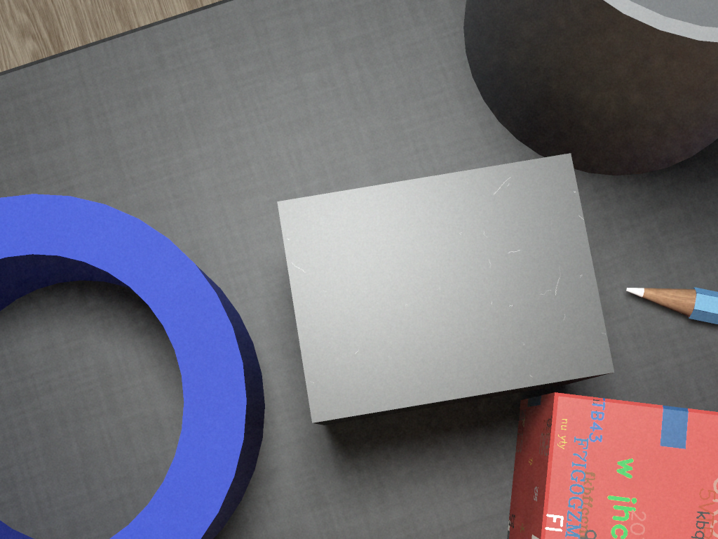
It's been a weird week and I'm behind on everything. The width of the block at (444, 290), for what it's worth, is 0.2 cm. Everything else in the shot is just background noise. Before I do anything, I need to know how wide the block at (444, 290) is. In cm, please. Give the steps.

0.2 cm can't be right, so I'll go by the picture.
Distance ≈ 26.1 cm
Endpoints: (295, 314), (593, 264)
Size in the image = sqrt((593 - 295)^2 + (314 - 264)^2) = 302 px
Focal length ≈ 1120 px
Actual size = distance * size in the image / focal length = 26.1 * 302 / 1120 = 7.0 cm
